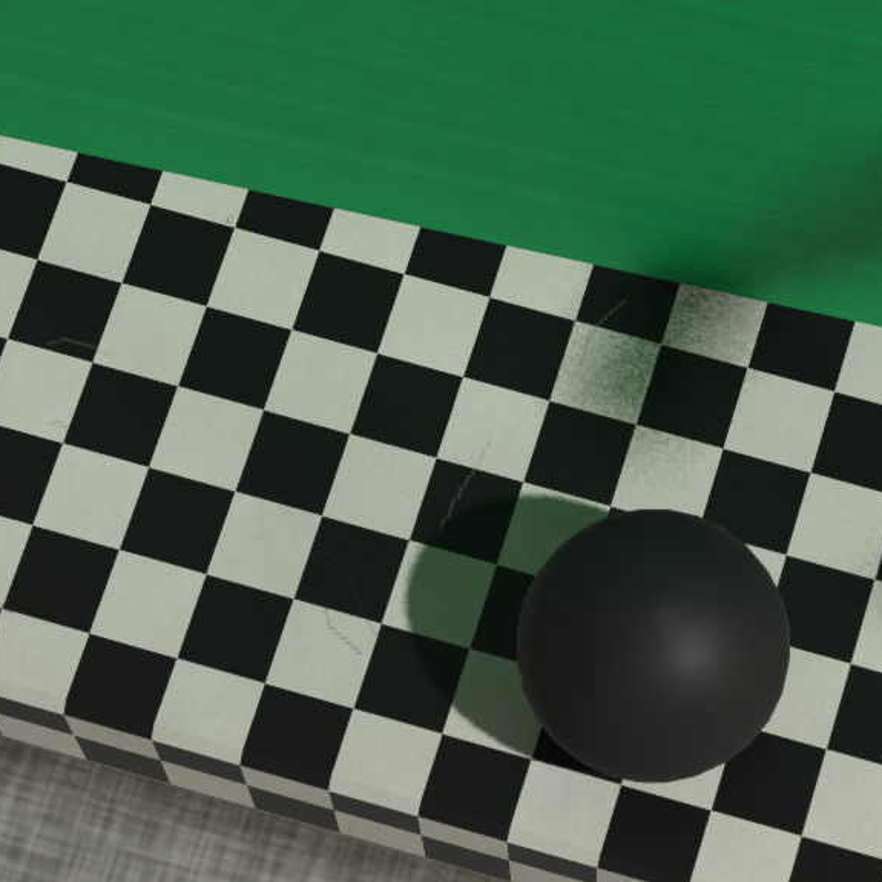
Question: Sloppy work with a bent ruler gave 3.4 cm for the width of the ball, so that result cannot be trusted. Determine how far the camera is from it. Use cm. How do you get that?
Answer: Actual size ≈ 3.9 cm
Edges: (517, 645), (789, 645)
Size in the image = 789 - 517 = 272 px
Focal length ≈ 3530 px
Depth = focal length * actual size / size in the image = 3530 * 3.9 / 272 = 50.6 cm
